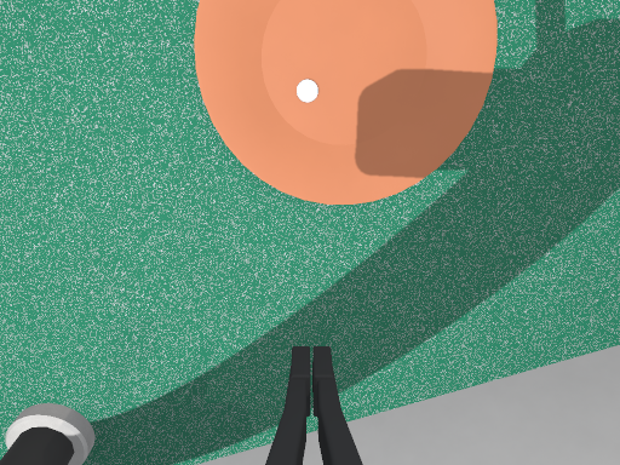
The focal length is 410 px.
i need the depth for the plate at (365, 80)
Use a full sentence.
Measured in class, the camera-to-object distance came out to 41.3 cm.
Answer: The plate at (365, 80) is at a depth of 41.3 cm.
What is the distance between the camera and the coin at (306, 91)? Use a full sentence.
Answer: The range from the camera to the coin at (306, 91) is 41.3 cm.
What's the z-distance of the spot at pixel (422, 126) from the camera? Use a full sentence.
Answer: The spot at pixel (422, 126) has a depth from the camera of 42.4 cm.
